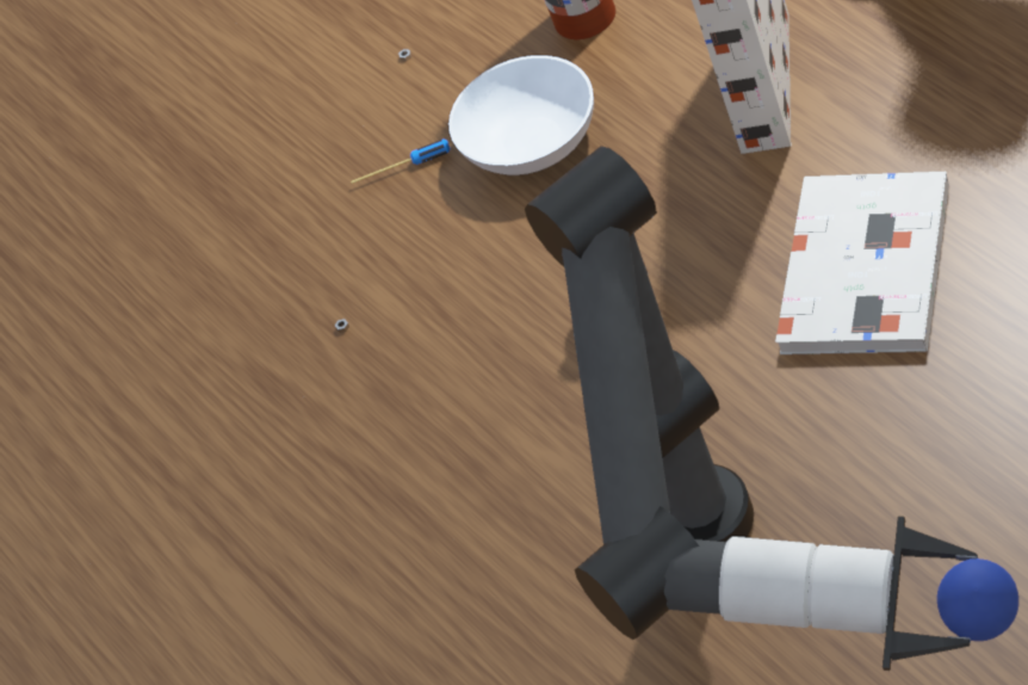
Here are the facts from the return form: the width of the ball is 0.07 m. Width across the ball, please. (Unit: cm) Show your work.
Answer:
True span = 7.0 cm (as stated)
Answer: 7.0 cm
